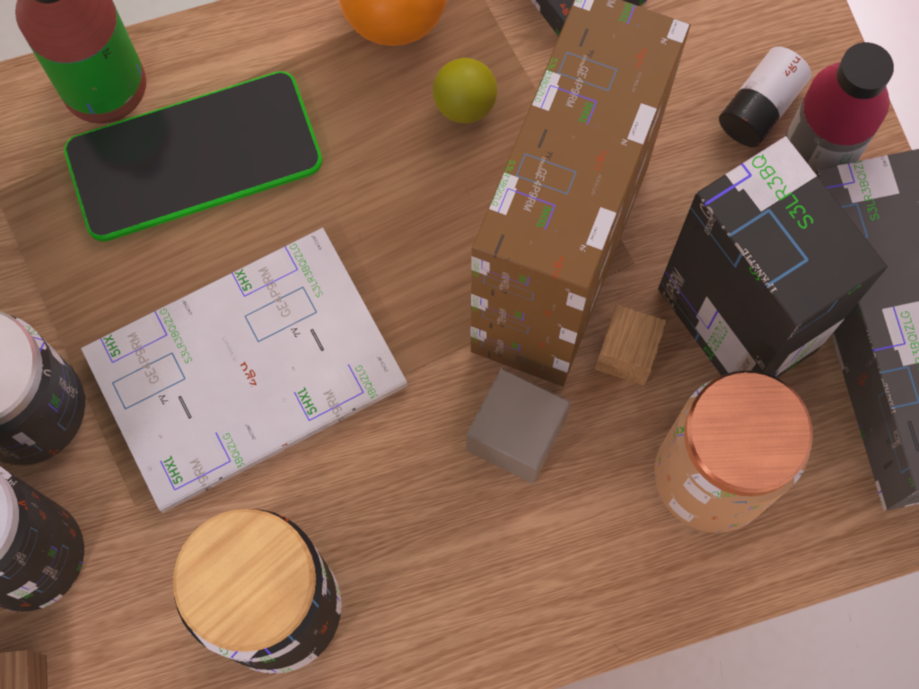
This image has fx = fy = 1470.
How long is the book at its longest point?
I'd put the book at 17.2 cm.

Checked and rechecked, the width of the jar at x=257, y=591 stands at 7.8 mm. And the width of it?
7.8 mm can't be right. It looks like about 7.8 cm.

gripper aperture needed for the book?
11.9 cm or so.

